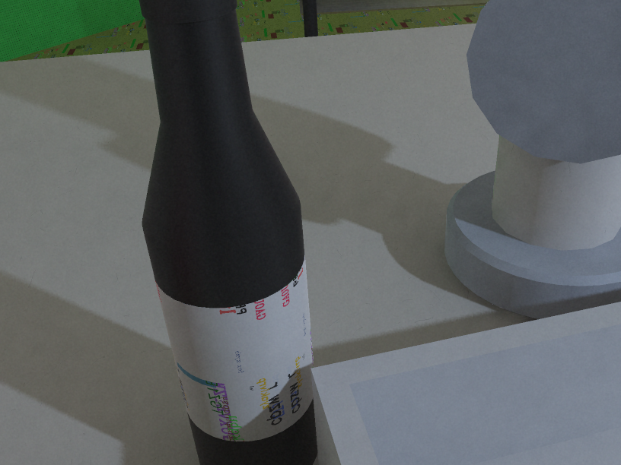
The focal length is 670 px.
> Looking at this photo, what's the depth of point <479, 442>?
It's roughly 30.3 cm from the lens.
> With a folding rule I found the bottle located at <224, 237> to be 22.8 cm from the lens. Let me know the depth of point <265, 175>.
23.2 cm.
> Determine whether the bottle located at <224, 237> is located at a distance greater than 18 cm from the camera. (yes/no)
Yes.
